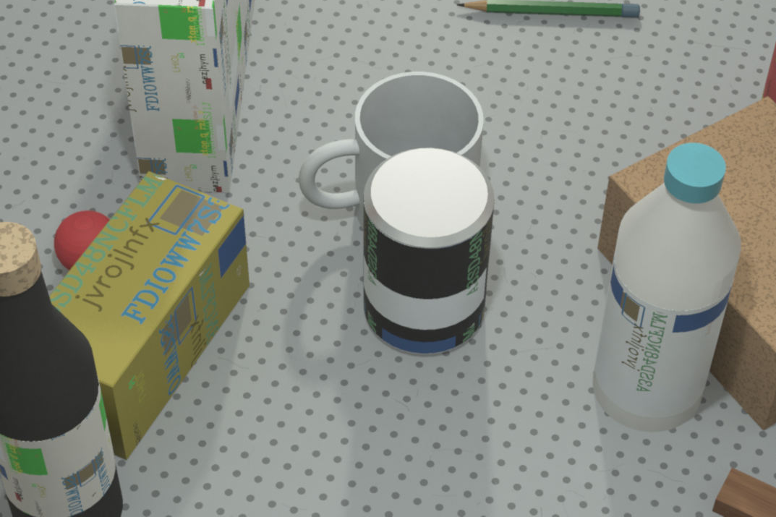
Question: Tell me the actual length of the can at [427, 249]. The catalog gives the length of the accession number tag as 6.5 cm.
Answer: 12.6 cm

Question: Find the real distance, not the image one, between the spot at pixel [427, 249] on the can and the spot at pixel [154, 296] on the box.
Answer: 15.5 cm

